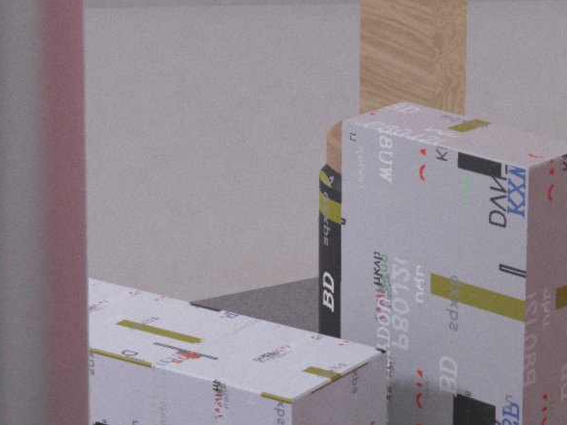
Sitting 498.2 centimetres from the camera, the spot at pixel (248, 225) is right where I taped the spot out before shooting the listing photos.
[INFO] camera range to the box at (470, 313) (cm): 153.2
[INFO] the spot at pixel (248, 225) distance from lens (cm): 498.2
